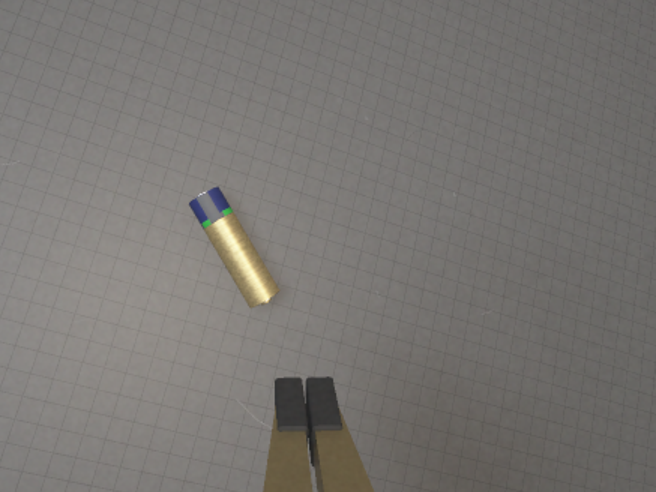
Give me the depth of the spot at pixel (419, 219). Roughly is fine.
I'd estimate 11 inches.
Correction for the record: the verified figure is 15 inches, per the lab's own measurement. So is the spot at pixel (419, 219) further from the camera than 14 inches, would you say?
Yes.
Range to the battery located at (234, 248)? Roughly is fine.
It's 12 inches away.
